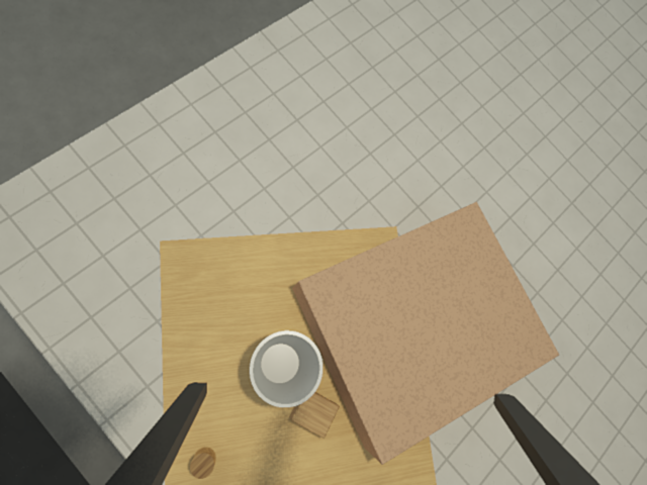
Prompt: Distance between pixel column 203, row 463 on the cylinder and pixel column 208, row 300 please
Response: 174 mm.

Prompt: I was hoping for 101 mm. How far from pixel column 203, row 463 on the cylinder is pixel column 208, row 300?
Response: 174 mm.

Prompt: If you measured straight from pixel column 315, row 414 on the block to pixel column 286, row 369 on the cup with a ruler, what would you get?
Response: 62 mm.

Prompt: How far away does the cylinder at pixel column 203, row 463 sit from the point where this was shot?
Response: 417 mm.

